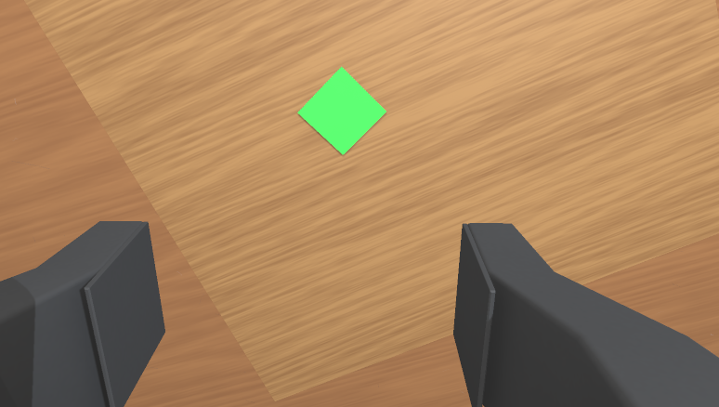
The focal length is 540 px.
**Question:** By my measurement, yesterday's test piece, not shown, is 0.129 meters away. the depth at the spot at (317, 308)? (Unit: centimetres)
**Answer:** 44.8

